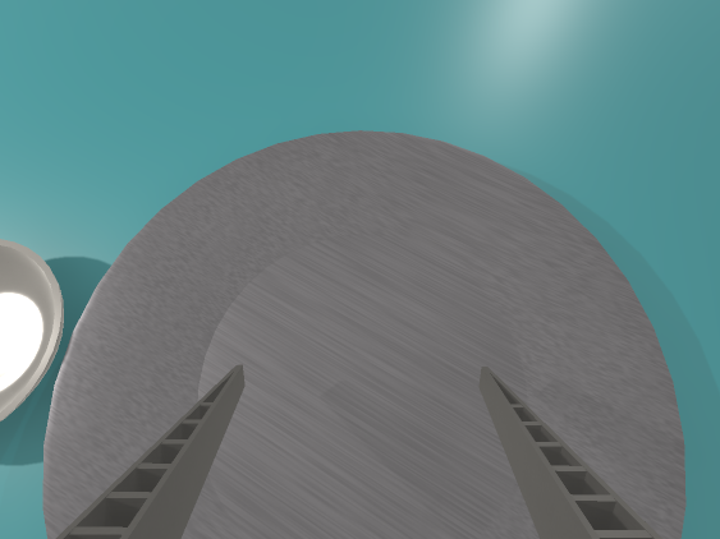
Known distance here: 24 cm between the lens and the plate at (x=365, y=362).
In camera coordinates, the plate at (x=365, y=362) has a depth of 24 cm.
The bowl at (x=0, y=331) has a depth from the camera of 25 cm.
